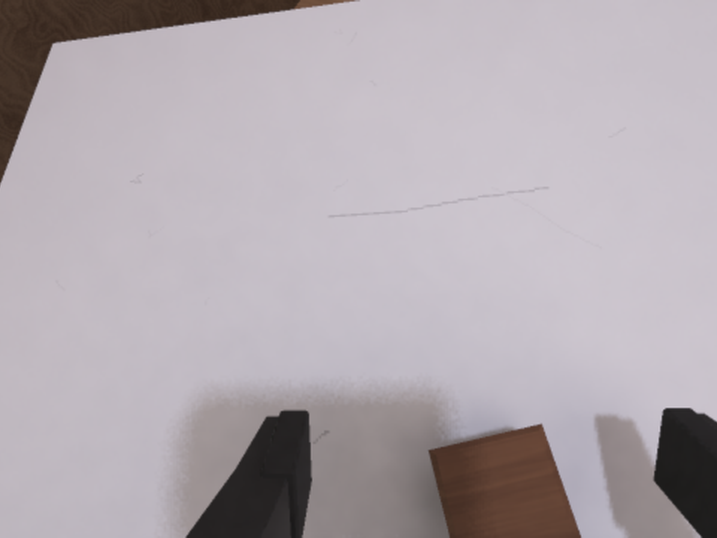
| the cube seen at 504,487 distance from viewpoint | 111mm |
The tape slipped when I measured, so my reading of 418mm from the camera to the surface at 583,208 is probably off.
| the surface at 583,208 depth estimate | 163mm |
